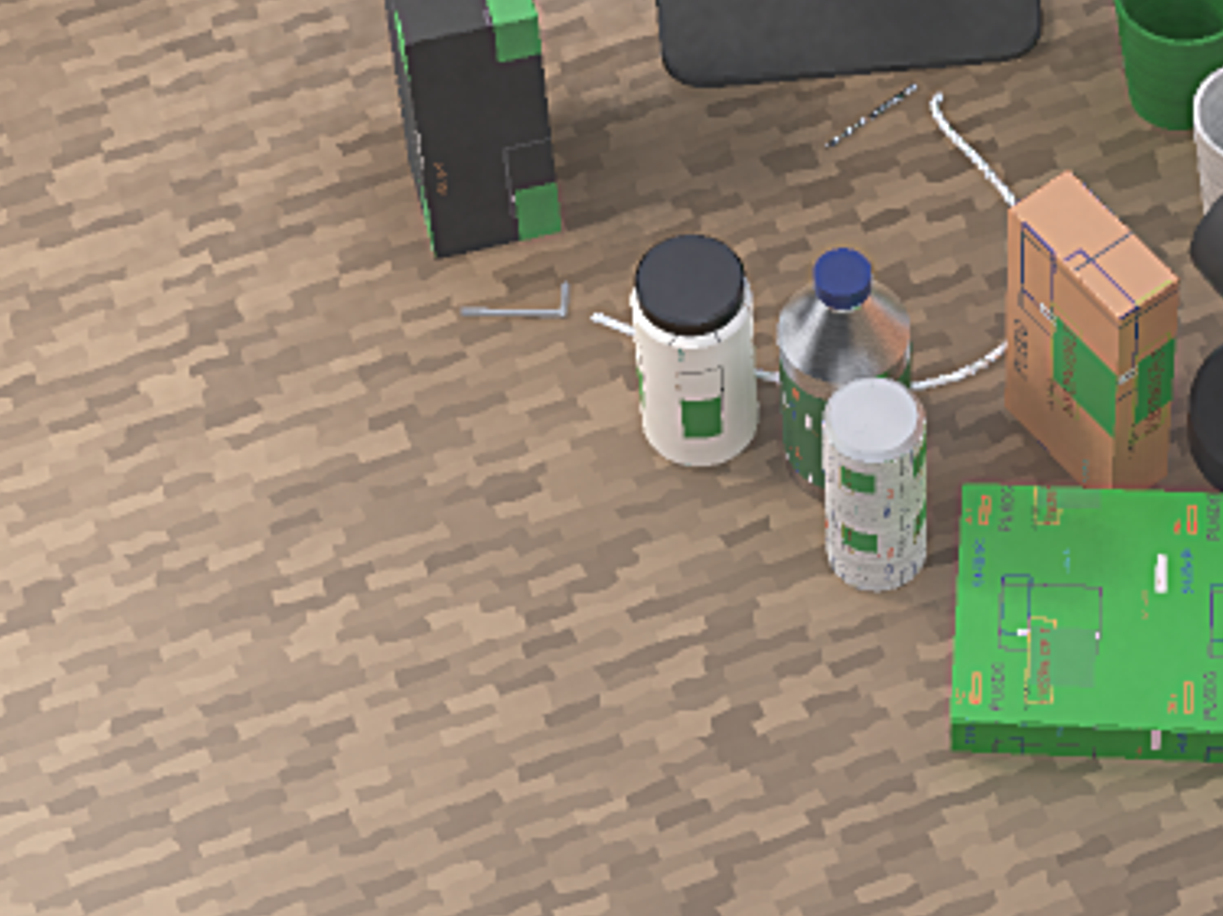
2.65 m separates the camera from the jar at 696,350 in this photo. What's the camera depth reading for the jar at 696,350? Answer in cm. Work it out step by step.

Depth ≈ 265.0 cm, as given
No estimate is needed, so the answer is 265.0 cm.
